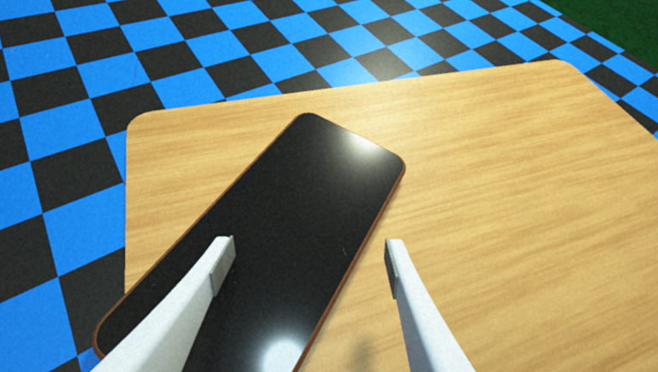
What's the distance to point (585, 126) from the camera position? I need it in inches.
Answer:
Looks like 8.8 inches.
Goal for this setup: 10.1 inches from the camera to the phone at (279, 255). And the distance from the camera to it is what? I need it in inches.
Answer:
The camera is 5.4 inches from the phone at (279, 255).
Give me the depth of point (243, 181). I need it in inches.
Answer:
6.1 inches.
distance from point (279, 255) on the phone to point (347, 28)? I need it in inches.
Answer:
I get 8.1 inches.
